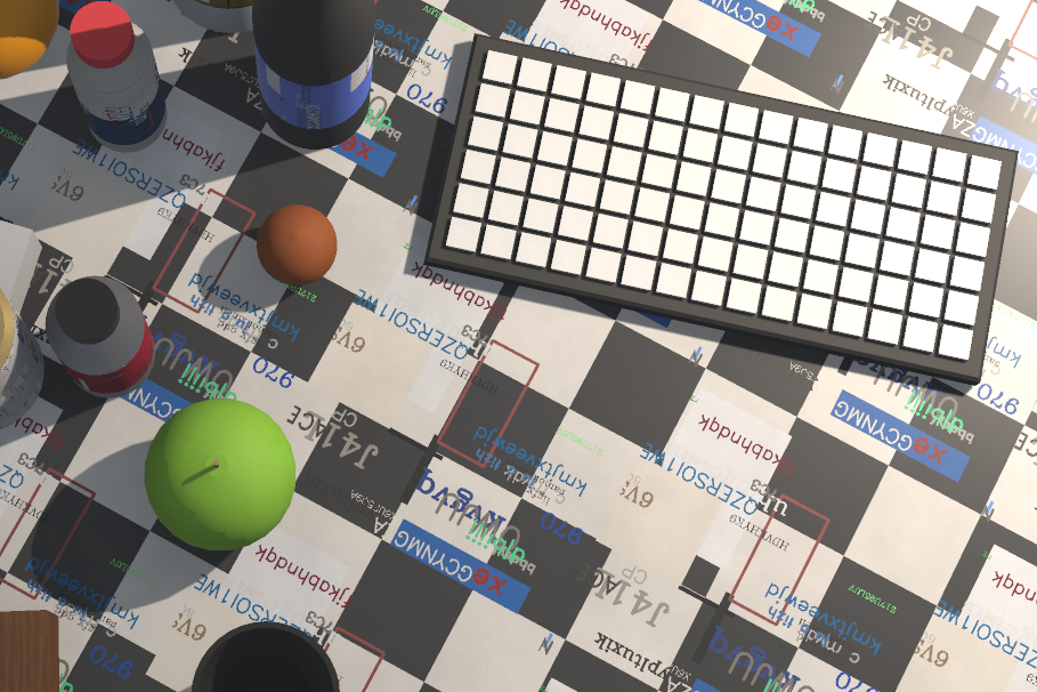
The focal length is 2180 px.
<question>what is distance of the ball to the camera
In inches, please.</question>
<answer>44.5 in</answer>
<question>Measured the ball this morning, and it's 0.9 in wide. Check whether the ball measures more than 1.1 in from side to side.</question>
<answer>no</answer>
